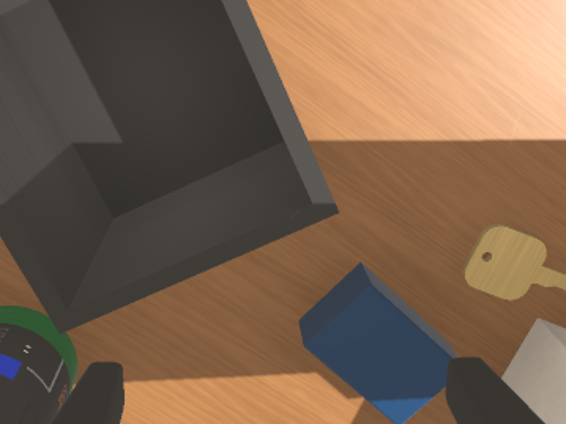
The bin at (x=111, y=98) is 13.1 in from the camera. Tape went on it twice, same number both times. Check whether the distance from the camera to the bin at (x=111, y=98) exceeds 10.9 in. yes
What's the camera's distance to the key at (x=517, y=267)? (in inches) approx. 14.9 in
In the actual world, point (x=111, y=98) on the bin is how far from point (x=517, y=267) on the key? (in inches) approx. 9.2 in
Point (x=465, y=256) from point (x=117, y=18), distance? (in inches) approx. 8.7 in
